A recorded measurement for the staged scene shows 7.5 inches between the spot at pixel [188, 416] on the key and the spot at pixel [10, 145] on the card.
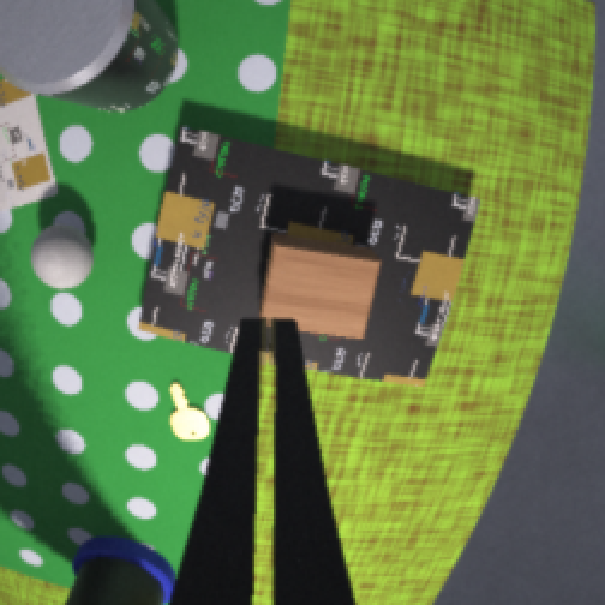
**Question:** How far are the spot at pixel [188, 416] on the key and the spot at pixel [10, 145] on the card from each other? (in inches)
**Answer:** 7.5 inches

